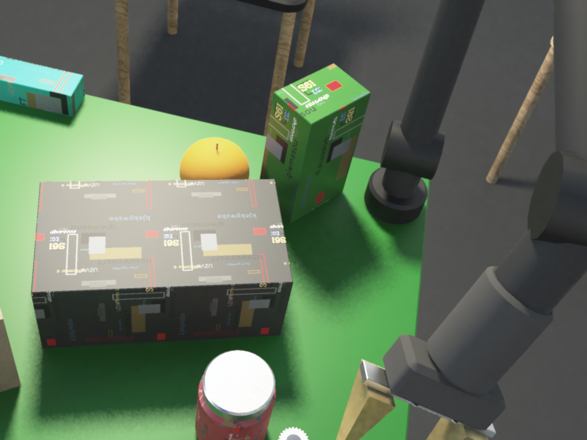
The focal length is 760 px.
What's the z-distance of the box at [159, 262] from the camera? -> 734 mm
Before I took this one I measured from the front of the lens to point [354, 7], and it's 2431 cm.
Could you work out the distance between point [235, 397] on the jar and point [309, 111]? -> 314 mm
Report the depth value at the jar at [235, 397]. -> 661 mm
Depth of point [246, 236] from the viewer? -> 770 mm
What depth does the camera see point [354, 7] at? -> That 2431 cm doesn't fit this picture. I'd estimate 2431 mm.
